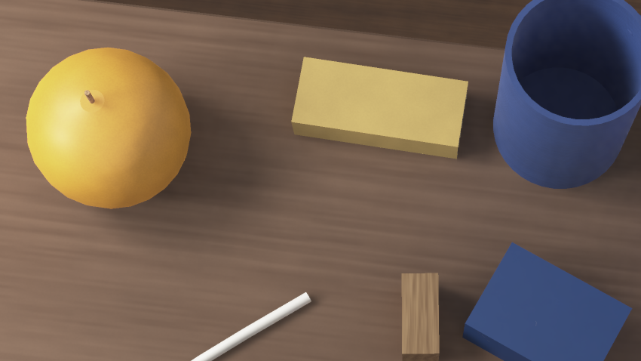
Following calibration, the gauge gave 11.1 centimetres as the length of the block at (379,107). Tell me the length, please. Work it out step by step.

Real span = 11.1 cm (given)
Answer: 11.1 cm
